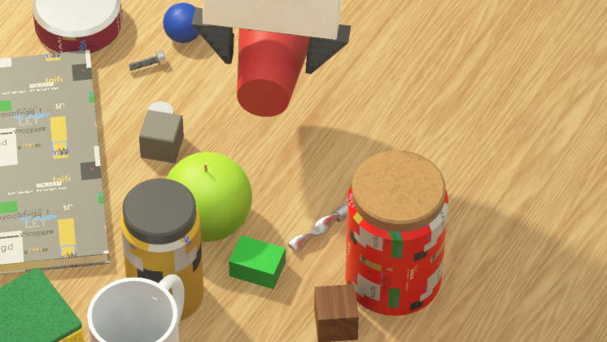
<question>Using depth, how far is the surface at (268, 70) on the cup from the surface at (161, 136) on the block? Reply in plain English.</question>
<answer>Straight line: 0.4 ft.</answer>
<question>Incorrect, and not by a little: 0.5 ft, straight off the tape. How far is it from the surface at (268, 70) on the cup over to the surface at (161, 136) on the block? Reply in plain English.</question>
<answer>Based on your figure, 0.5 ft.</answer>
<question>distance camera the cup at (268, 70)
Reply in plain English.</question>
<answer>The depth is 7.2 ft.</answer>
